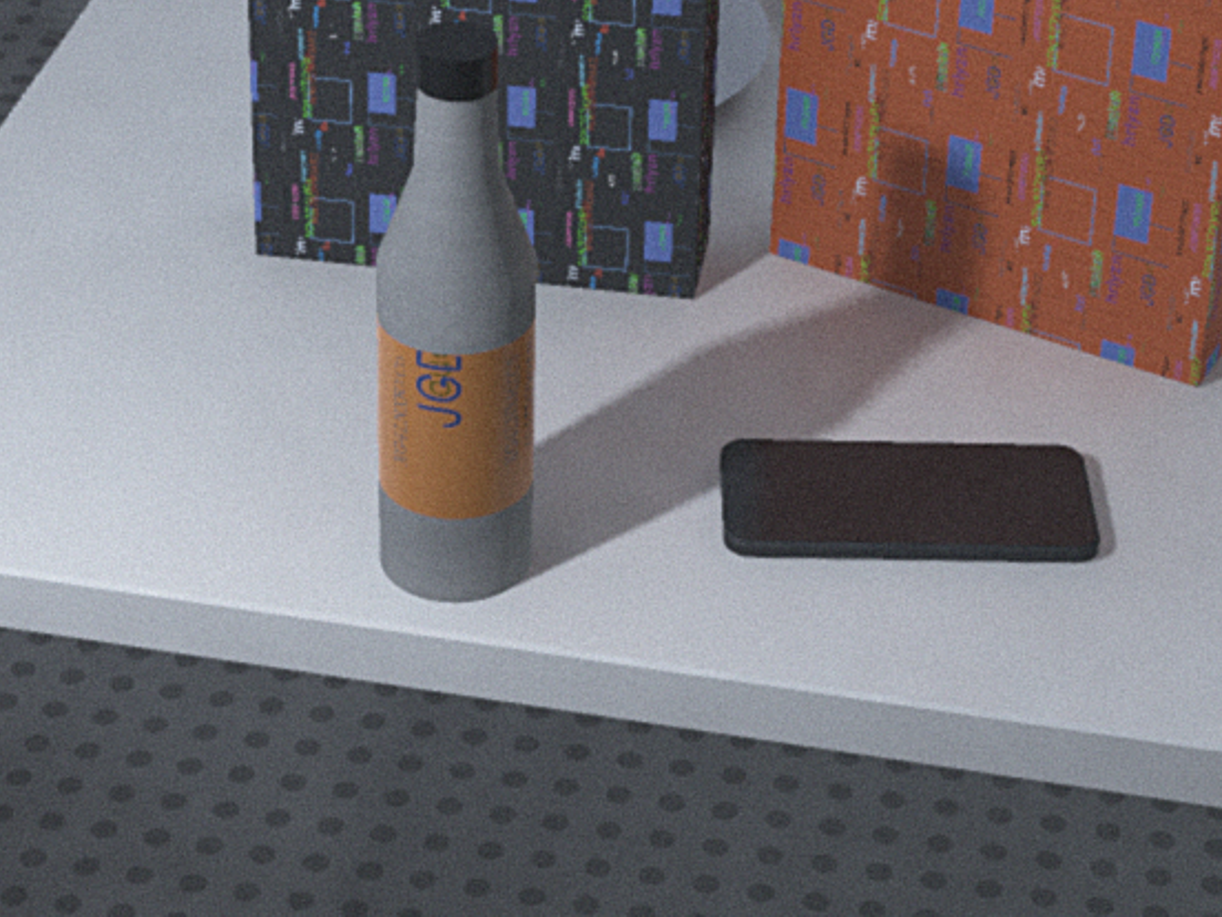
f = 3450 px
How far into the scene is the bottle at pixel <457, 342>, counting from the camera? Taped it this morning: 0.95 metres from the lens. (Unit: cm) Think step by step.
Distance from the camera = 95.0 cm (as stated)
Answer: 95.0 cm
